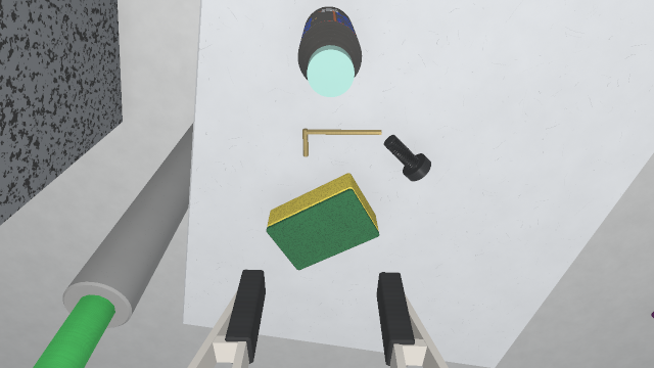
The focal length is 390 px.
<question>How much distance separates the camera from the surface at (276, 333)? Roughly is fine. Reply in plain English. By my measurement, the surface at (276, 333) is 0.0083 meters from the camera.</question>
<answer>About 0.58 meters, going by the photo. Is 0.0083 meters a typo?</answer>
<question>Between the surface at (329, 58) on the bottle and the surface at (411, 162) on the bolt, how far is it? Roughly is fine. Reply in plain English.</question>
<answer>It's about 0.2 meters.</answer>
